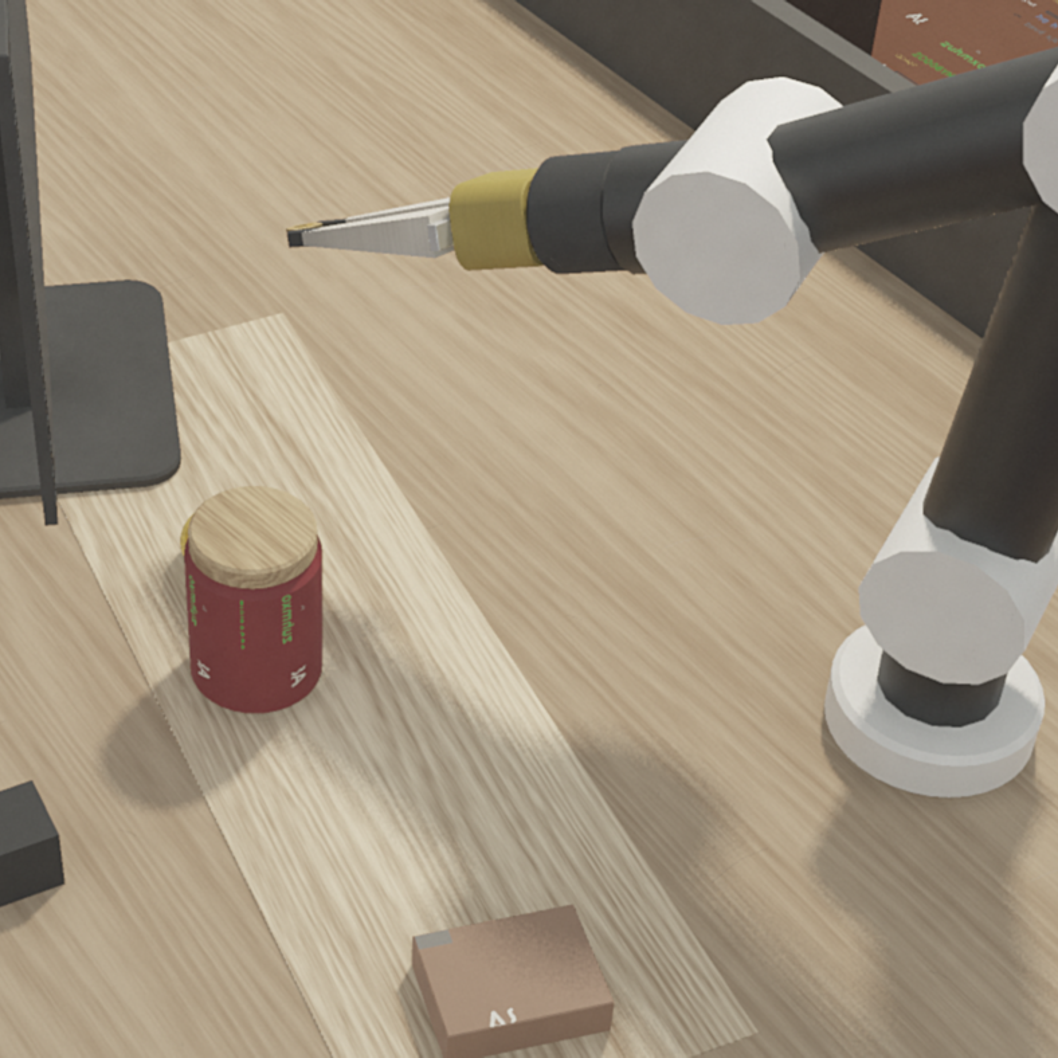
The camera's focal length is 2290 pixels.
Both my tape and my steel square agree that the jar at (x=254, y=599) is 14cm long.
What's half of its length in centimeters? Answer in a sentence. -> It works out to 7cm.
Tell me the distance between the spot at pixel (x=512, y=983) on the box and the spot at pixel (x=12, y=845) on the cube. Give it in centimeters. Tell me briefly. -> 28.7cm
